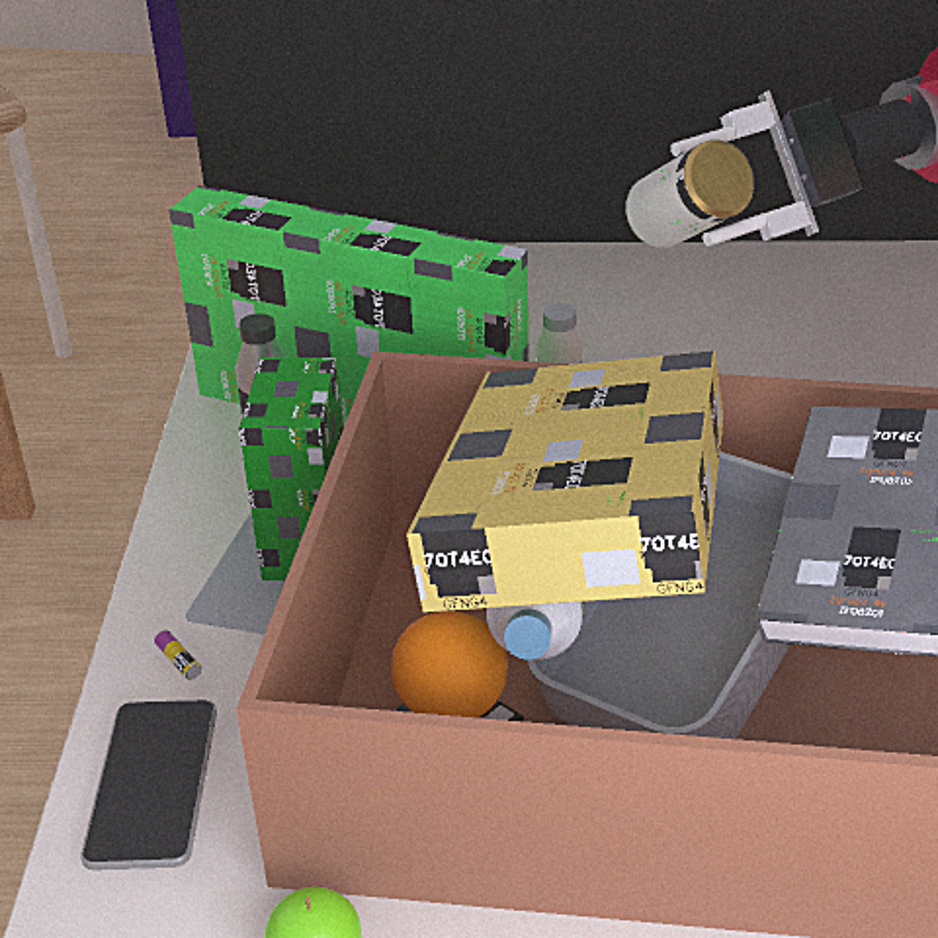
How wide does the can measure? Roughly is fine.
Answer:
6 centimetres
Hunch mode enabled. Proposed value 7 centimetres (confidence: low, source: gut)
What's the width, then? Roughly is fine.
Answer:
6 centimetres
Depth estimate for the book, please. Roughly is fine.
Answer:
109 centimetres
